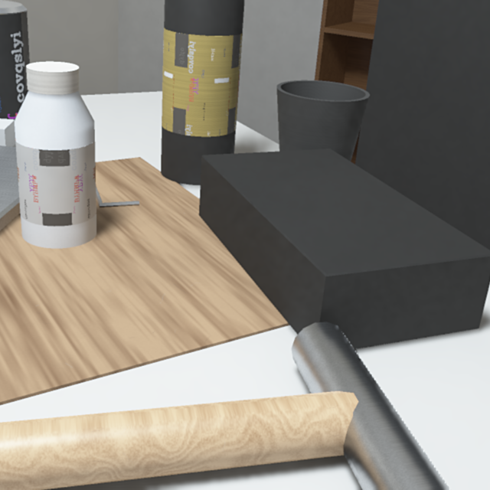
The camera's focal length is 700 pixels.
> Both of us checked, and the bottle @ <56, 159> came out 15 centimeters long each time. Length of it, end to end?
15 centimeters
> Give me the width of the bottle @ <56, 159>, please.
6.1 centimeters
